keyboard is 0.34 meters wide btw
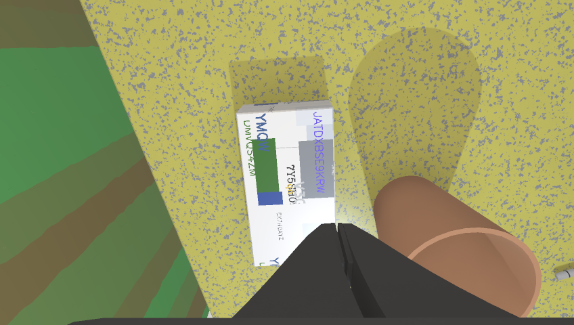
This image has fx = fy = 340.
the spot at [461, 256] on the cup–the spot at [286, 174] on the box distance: 0.148 meters
